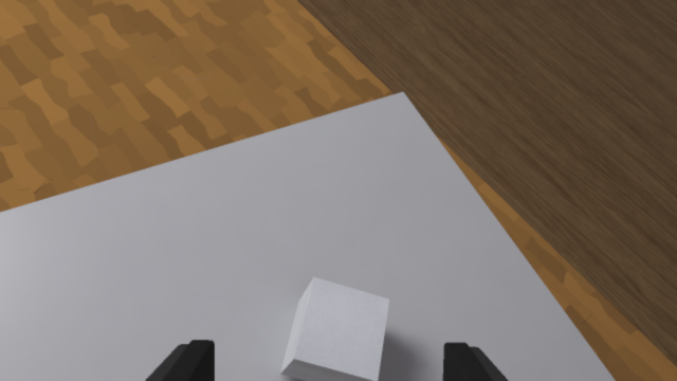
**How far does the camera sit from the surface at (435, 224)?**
25.7 cm

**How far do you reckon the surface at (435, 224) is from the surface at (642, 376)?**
13.2 cm

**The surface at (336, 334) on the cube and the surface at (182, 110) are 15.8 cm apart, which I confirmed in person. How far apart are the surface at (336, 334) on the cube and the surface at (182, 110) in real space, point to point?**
15.8 cm

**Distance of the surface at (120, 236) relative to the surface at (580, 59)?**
218 cm

